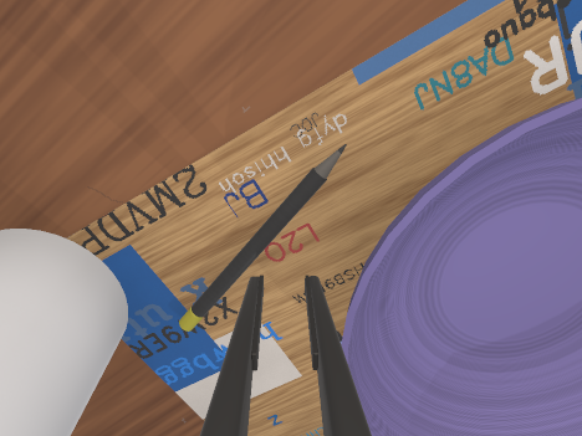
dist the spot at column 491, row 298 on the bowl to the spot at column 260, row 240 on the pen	0.123 m
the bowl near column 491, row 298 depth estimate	0.19 m
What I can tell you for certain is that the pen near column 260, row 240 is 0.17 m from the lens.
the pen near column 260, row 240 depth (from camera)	0.17 m
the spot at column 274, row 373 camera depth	0.217 m
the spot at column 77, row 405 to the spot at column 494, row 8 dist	0.224 m
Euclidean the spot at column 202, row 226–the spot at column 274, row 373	0.102 m
